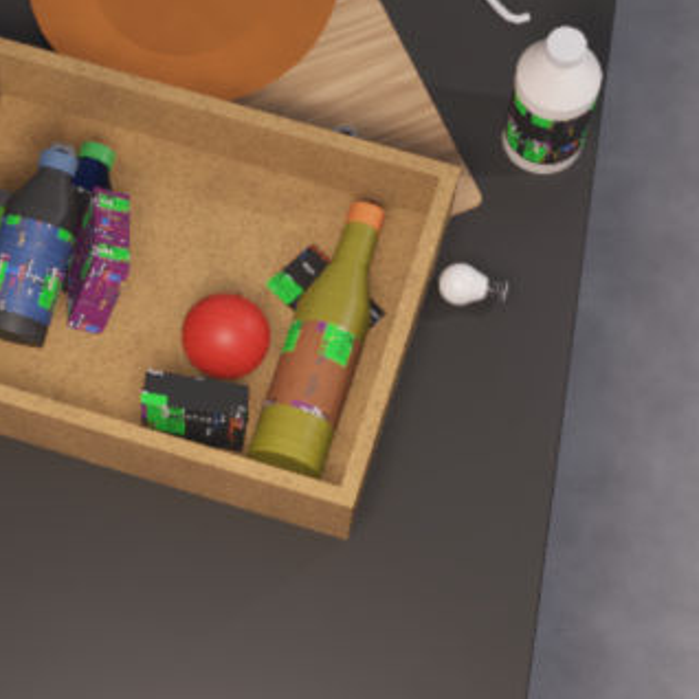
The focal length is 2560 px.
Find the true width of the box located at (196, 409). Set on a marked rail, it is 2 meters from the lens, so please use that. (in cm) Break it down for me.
Depth: about 200.0 cm (your figure)
Edges: (142, 402), (246, 419)
Size in the image = sqrt((246 - 142)^2 + (419 - 402)^2) = 105 px
Physical size = depth * size in the image / focal length = 200.0 * 105 / 2560 = 8.2 cm
